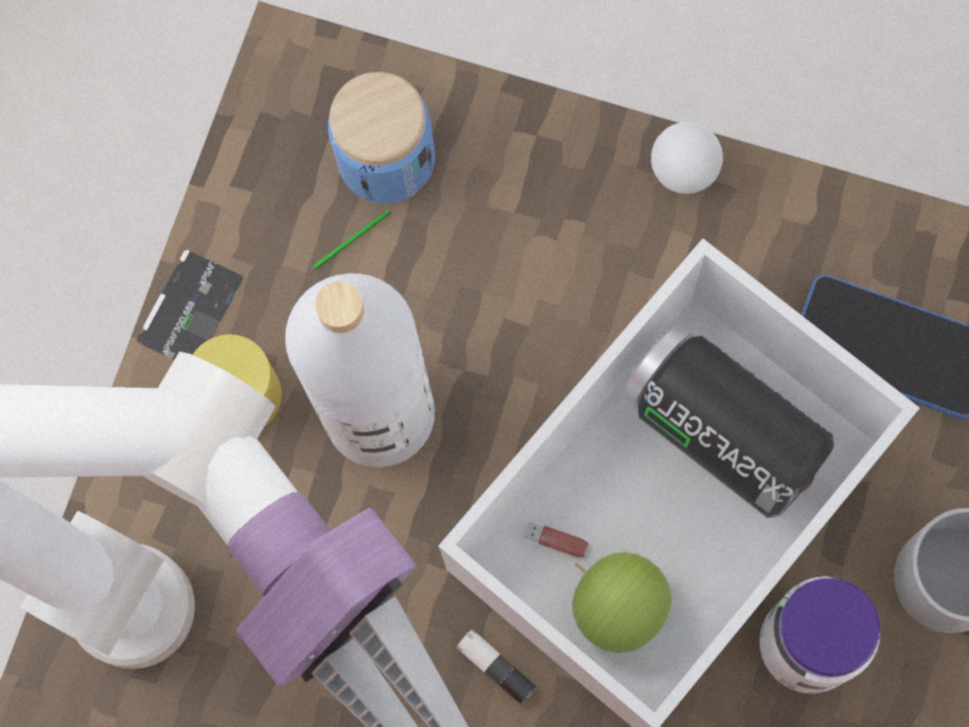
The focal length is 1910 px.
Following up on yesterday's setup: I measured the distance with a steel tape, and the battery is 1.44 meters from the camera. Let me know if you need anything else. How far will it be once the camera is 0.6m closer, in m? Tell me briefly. That comes to 0.84m.
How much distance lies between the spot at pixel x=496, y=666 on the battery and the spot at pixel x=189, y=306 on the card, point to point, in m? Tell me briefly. It comes to 0.38m.
